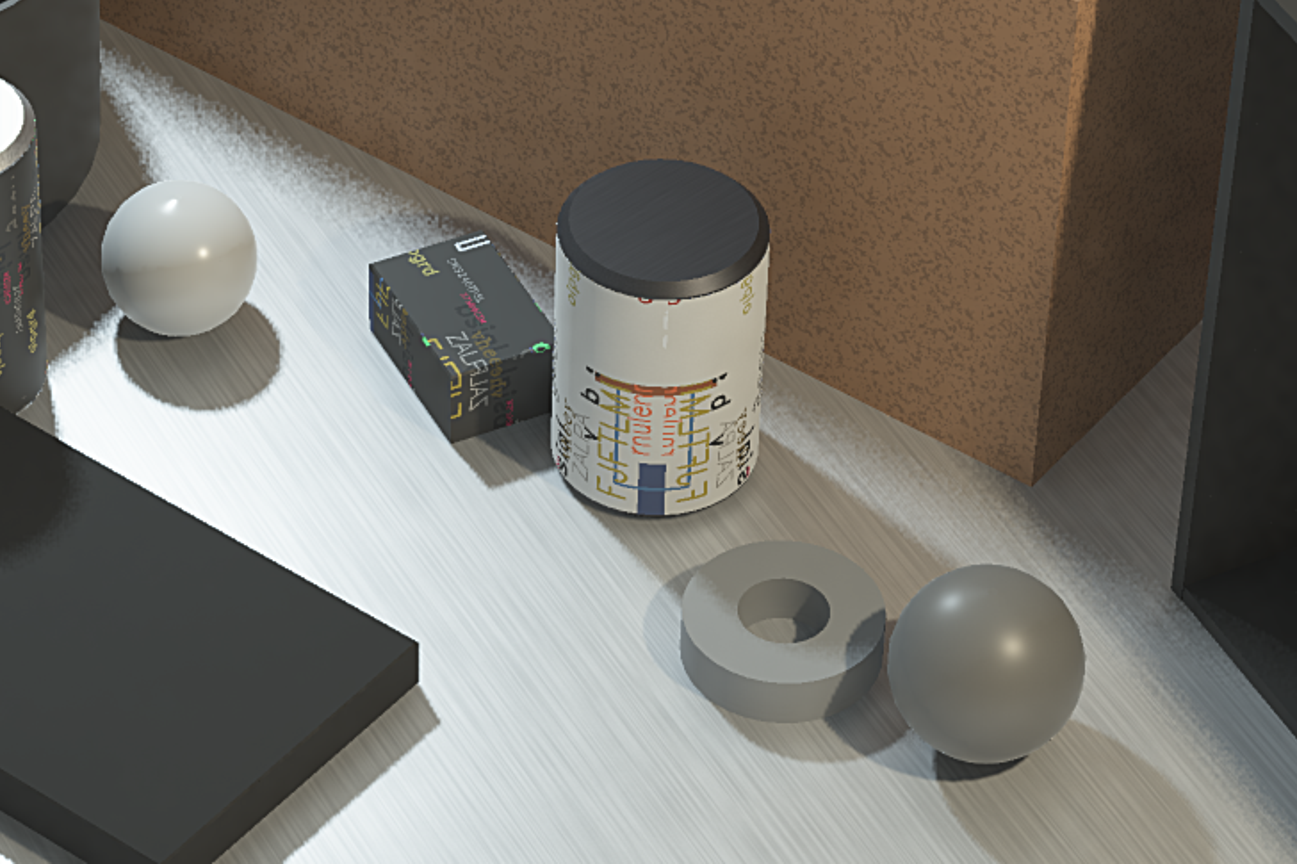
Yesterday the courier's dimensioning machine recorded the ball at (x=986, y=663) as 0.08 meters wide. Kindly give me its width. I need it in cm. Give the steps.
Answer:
Physical size = 8.0 cm (from the question)
So the width is 8.0 cm.
